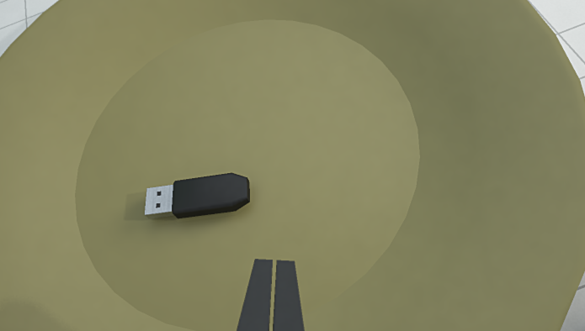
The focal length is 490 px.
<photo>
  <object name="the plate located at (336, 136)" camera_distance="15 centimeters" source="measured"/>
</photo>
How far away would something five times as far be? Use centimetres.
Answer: That comes to 75 centimeters.
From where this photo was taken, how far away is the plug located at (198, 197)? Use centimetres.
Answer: The camera is 14 centimeters from the plug located at (198, 197).
